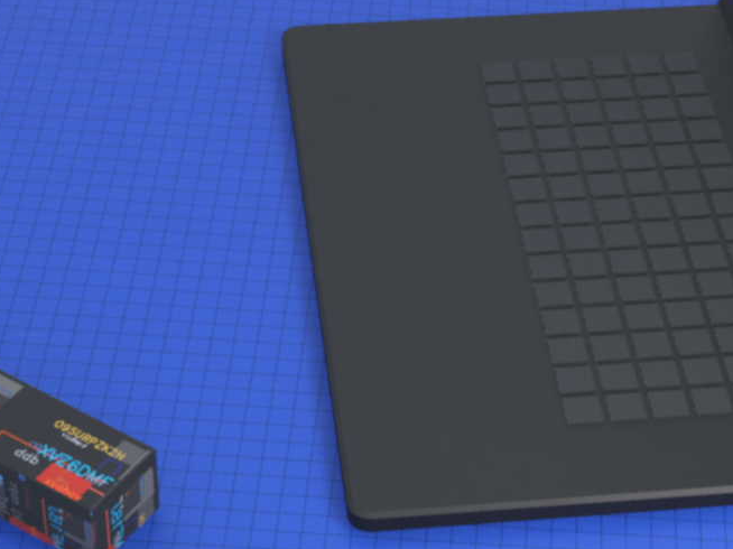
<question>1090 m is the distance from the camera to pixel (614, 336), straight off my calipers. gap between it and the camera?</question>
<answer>About 1090 millimeters, going by the photo. Is 1090 m a typo?</answer>
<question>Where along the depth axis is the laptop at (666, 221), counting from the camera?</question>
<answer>1151 millimeters</answer>
